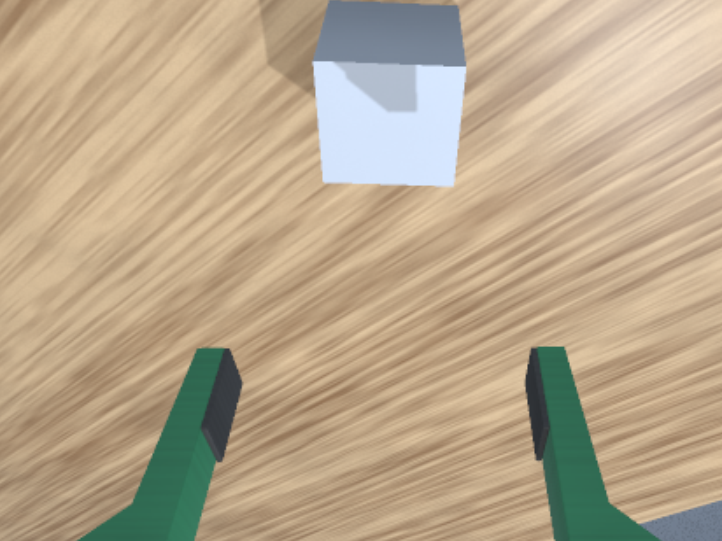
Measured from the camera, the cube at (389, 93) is 15 centimetres away.
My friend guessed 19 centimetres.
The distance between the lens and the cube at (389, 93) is 15 centimetres.
